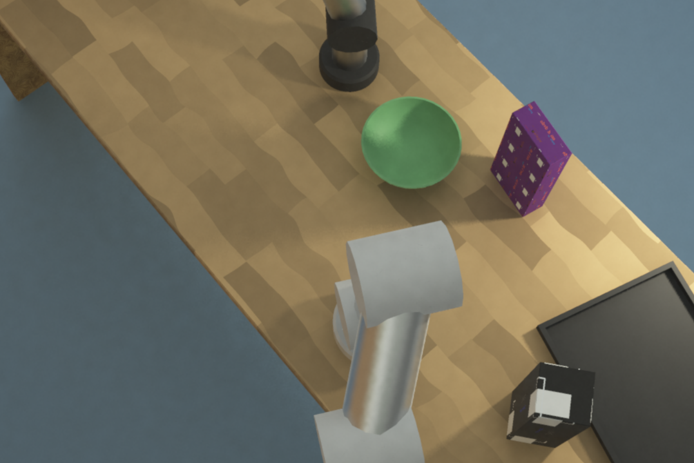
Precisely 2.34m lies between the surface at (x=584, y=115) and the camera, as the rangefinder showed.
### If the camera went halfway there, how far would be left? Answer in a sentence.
Going by the figure you gave, it's 1.17m.

